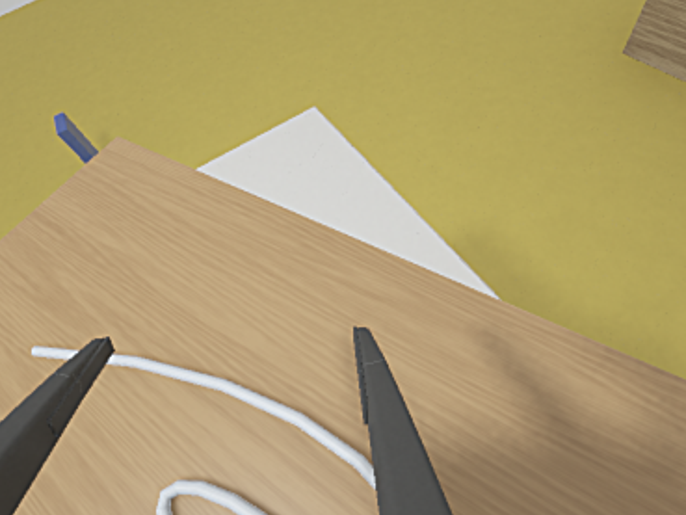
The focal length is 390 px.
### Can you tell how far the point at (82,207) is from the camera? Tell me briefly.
The point at (82,207) is at a depth of 13.1 inches.

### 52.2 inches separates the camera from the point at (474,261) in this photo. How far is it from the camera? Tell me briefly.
Along the camera's viewing axis, the point at (474,261) is 52.2 inches out.

